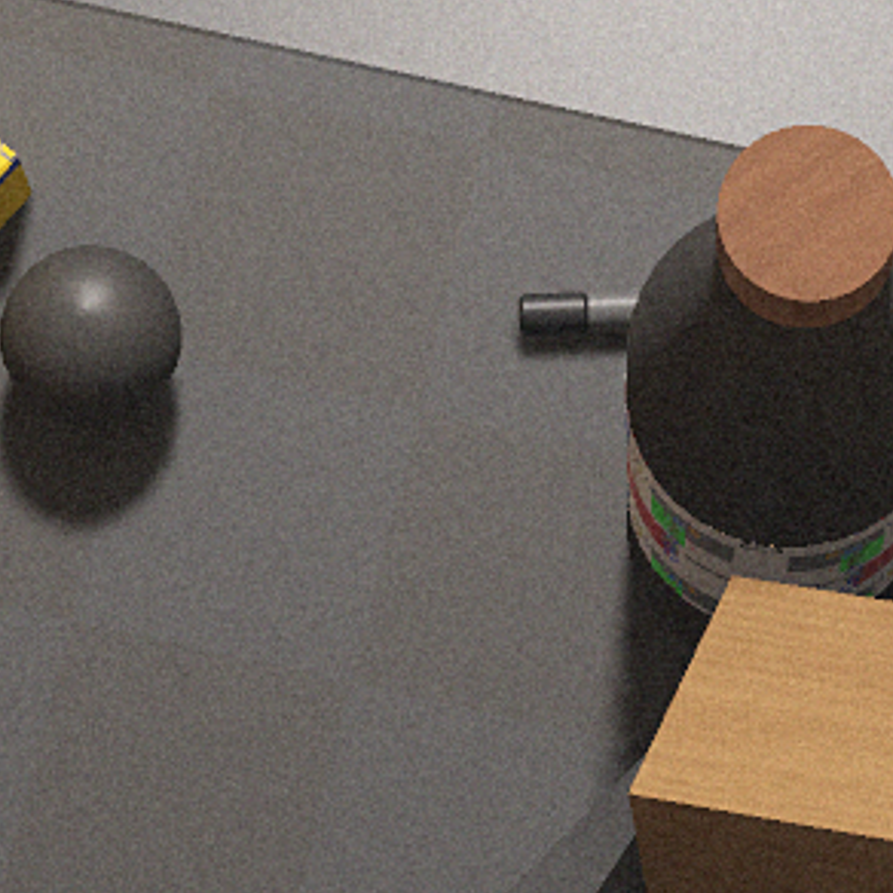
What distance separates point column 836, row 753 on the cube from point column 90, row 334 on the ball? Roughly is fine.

25 cm.

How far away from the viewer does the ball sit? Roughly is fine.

104 cm.

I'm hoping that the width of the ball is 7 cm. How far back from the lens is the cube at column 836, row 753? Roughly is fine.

85 cm.

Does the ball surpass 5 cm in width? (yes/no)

No.

